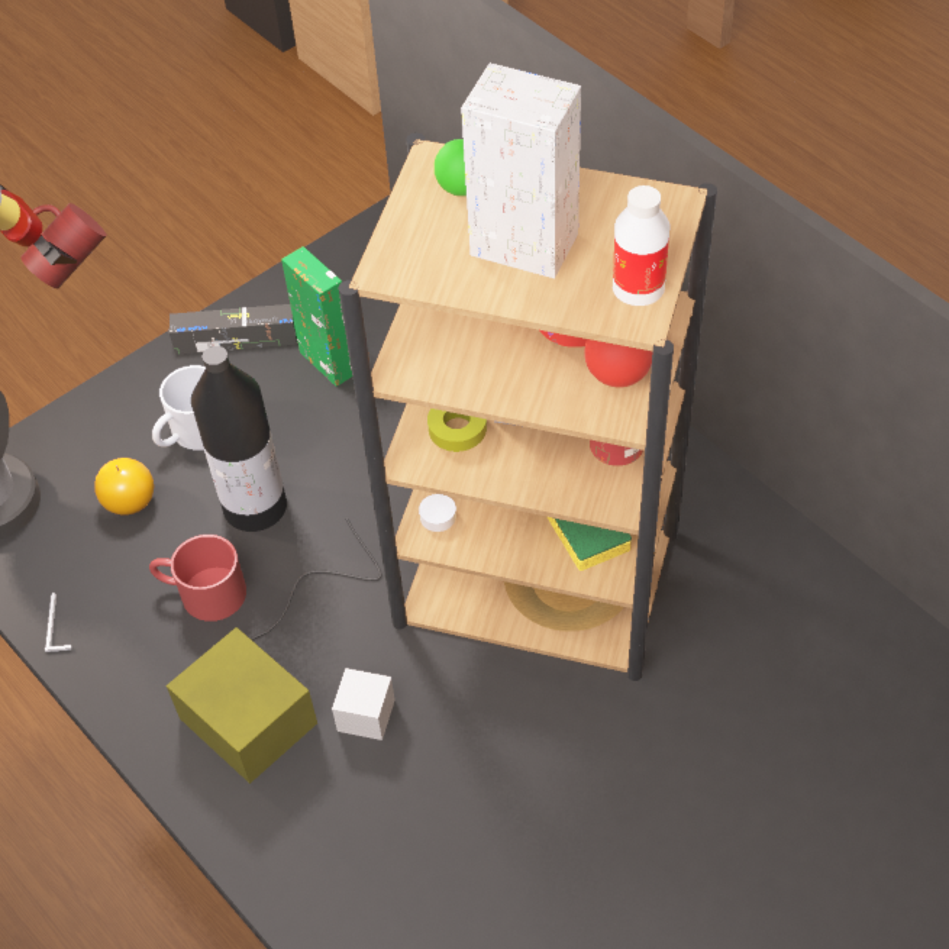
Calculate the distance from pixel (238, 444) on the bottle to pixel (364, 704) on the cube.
Estimated: 1.2ft.

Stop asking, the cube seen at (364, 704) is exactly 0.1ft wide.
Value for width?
0.1ft wide.

